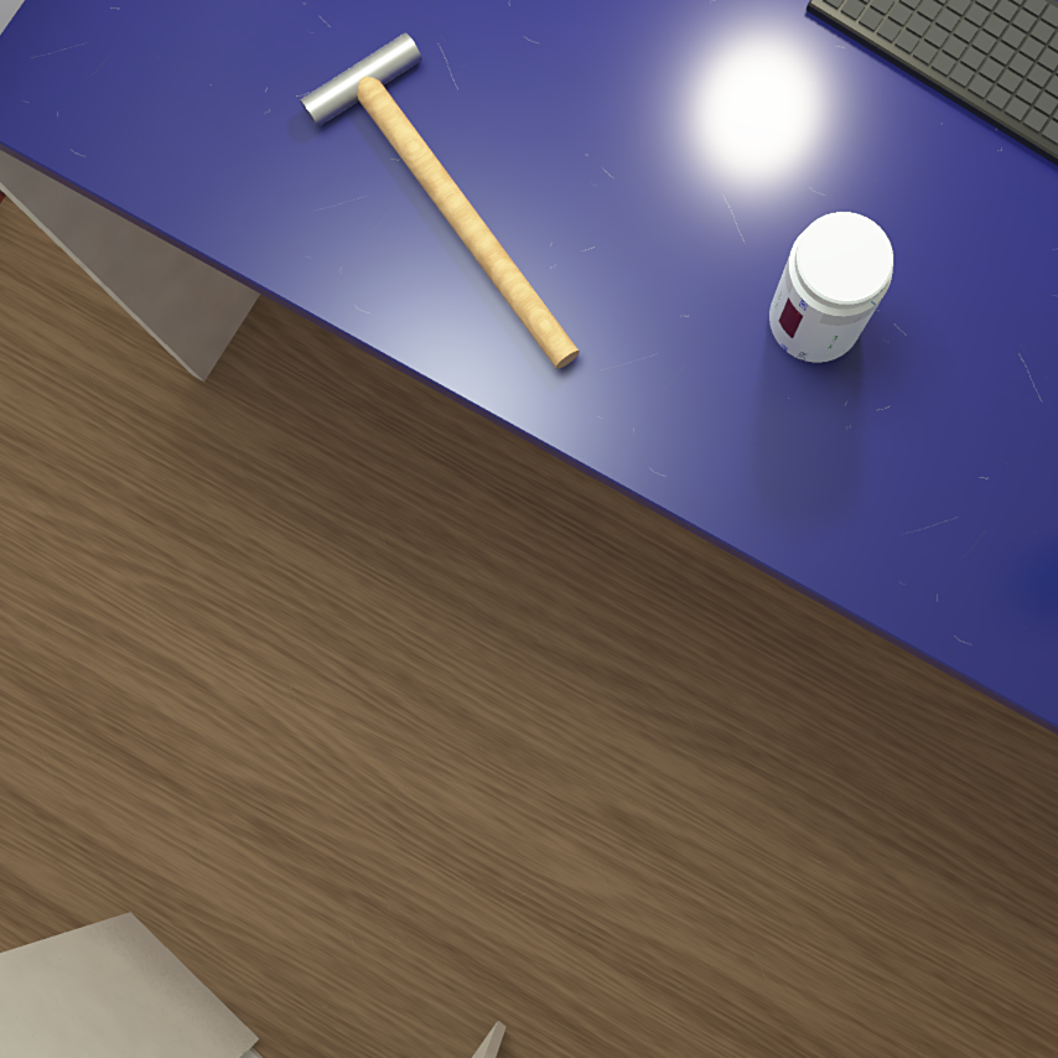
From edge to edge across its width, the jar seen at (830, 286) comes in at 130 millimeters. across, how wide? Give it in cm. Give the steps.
True size ~ 13.0 cm (as stated)
No estimate is needed, so the answer is 13.0 cm.
